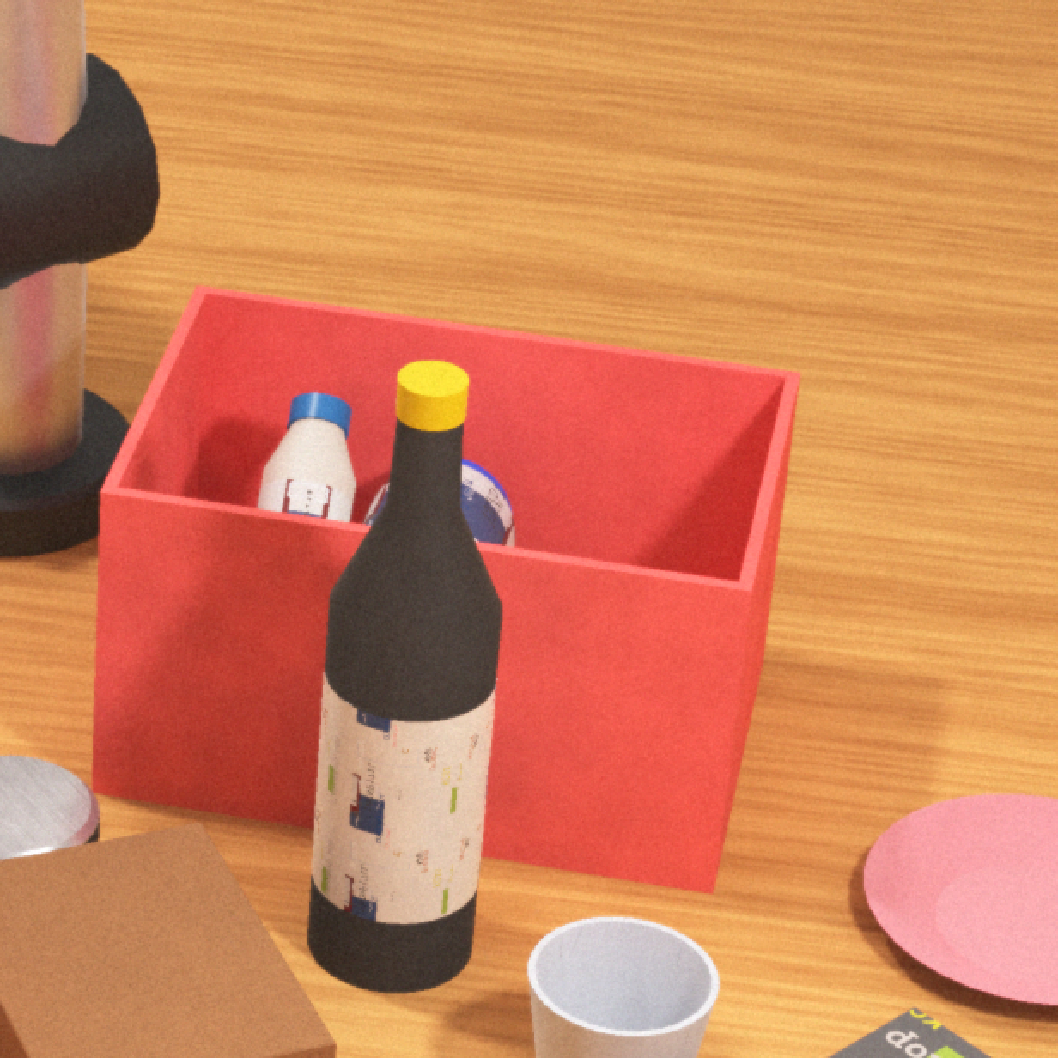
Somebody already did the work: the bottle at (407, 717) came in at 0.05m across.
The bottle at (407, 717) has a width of 0.05m.
